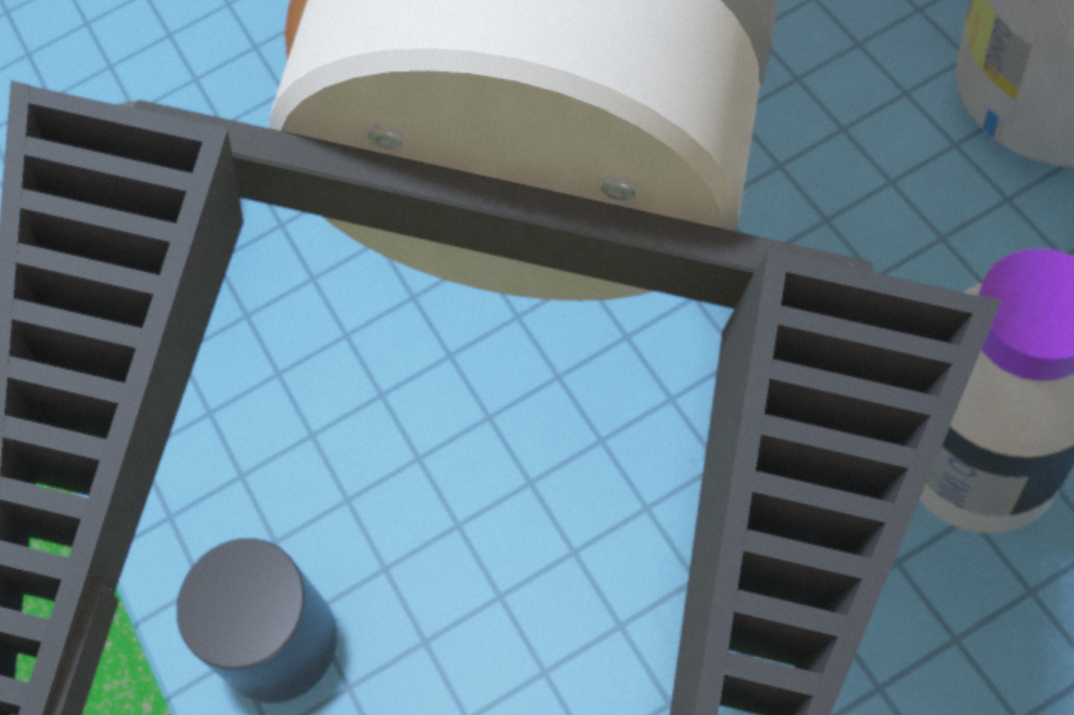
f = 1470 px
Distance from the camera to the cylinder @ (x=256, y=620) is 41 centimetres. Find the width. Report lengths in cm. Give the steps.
Distance from the camera = 41.0 cm, as given
Edge pixels: (204, 663), (309, 580)
Apparent size = √((309 - 204)² + (663 - 580)²) = 134 px
Physical size = distance from the camera × apparent size / focal length = 41.0 × 134 / 1470 = 3.7 cm
